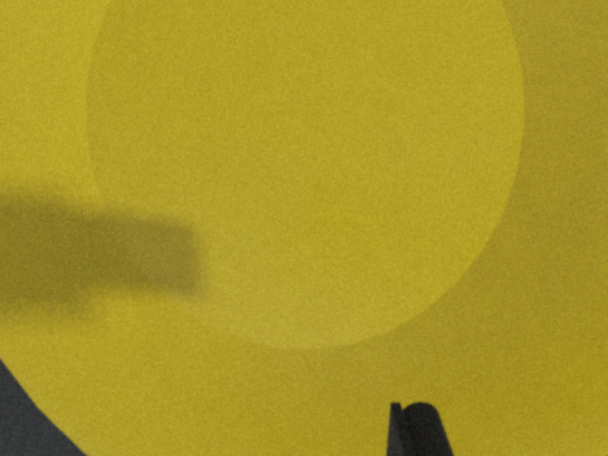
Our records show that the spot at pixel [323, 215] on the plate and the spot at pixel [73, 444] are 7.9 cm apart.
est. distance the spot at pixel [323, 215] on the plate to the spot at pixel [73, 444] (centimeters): 7.9
